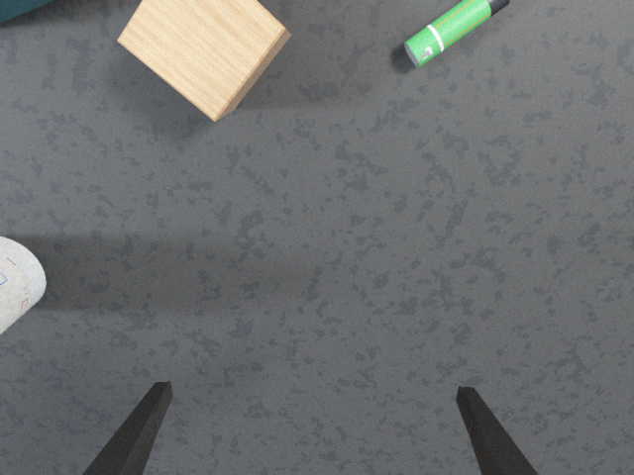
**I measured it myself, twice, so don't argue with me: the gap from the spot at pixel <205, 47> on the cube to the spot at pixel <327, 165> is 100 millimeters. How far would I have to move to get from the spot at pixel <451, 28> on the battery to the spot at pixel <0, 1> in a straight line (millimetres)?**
Roughly 218 millimeters.

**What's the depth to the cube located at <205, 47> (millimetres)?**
Roughly 182 millimeters.

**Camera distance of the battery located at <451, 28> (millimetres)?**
Roughly 213 millimeters.

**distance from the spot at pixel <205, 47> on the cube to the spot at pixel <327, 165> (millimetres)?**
100 millimeters.

